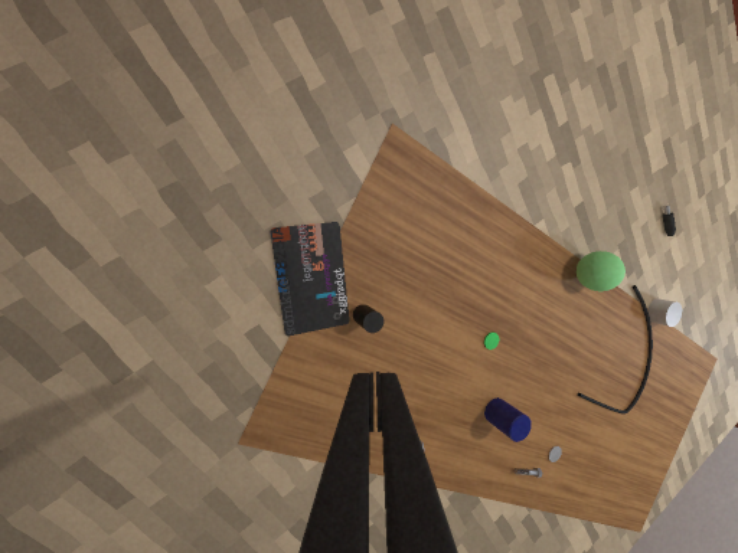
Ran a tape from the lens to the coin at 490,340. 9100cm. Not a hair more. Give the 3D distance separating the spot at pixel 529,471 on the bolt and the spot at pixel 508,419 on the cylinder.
Roughly 11.3cm in a straight line.
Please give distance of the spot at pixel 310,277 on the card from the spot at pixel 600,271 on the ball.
Just about 28.9cm.
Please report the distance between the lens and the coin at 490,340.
About 34.2cm, going by the photo. Is 9100cm a typo?
